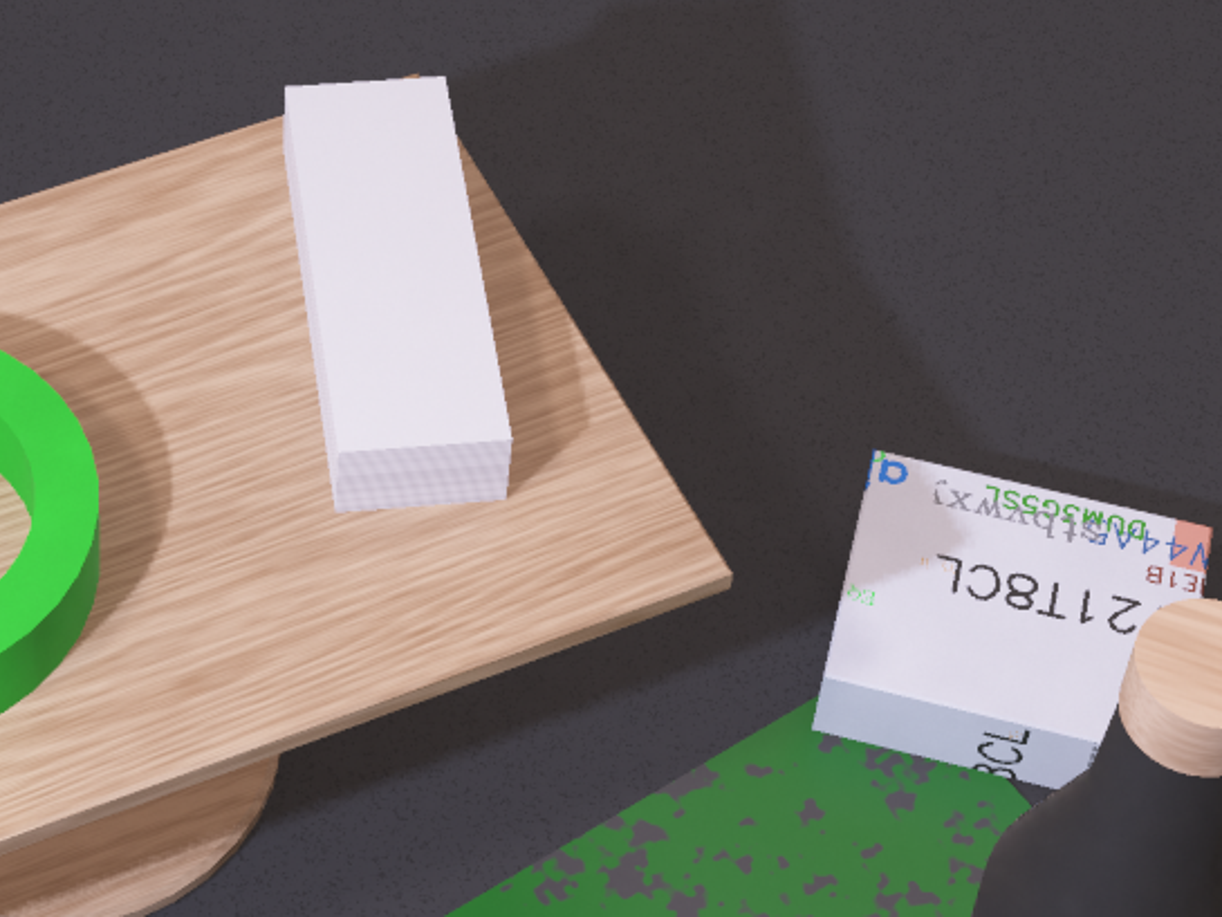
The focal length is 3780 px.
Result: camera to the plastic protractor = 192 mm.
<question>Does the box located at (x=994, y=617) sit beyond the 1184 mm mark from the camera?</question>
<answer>no</answer>
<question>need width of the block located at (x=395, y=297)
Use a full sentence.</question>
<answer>The width of the block located at (x=395, y=297) is 44 mm.</answer>
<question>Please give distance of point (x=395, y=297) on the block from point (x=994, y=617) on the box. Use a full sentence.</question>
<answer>As the crow flies, point (x=395, y=297) on the block to point (x=994, y=617) on the box is 192 mm.</answer>
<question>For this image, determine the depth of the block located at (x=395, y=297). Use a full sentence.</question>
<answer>The block located at (x=395, y=297) has a depth from the camera of 919 mm.</answer>
